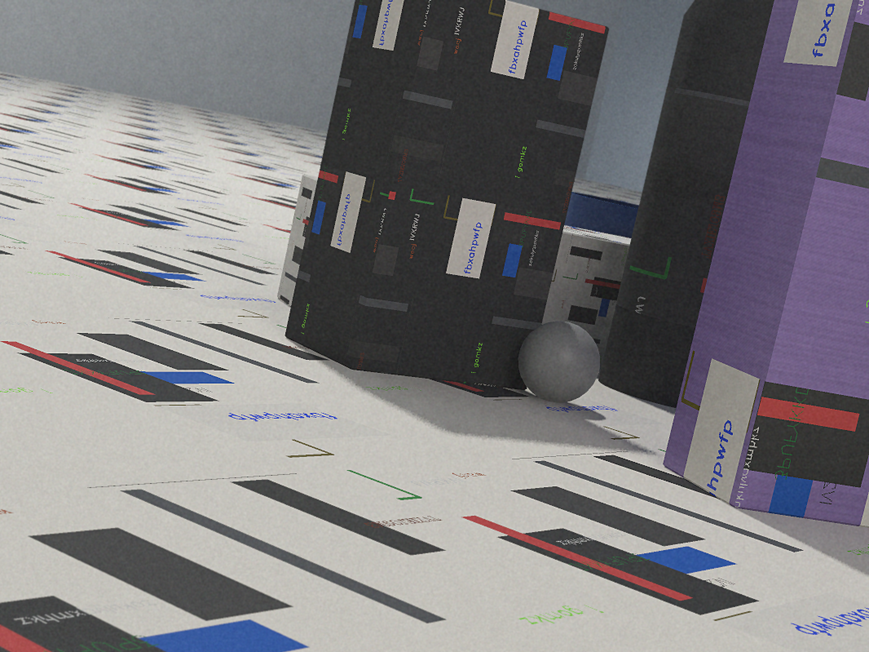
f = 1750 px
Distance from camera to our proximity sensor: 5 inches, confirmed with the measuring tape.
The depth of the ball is 30 inches.
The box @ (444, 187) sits 30 inches from the camera.
